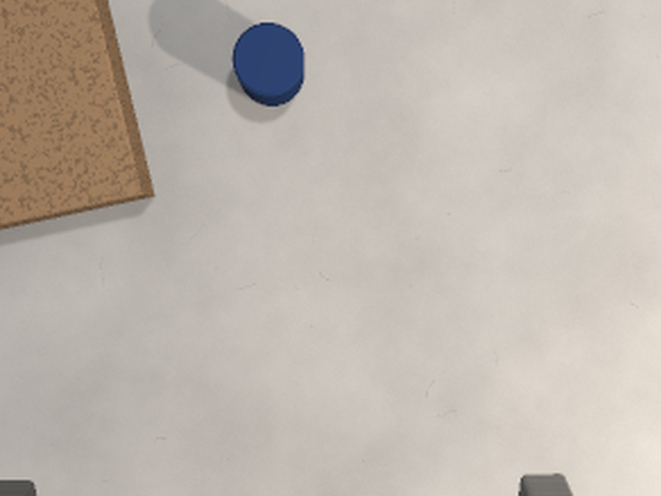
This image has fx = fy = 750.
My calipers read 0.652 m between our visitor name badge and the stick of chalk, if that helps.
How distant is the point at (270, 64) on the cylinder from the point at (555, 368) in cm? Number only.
18.6
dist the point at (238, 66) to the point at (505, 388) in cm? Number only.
18.5
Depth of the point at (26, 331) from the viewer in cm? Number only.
33.5
